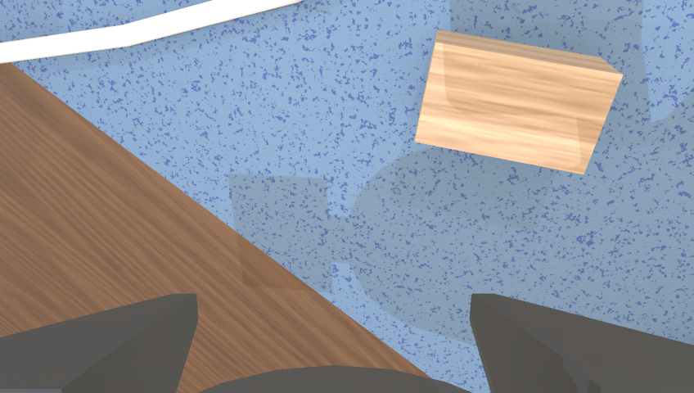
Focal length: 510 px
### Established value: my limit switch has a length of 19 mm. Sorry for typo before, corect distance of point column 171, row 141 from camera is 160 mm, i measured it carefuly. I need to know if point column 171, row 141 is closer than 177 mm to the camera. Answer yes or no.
yes

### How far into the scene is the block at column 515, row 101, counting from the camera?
117 mm

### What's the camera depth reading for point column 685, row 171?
136 mm

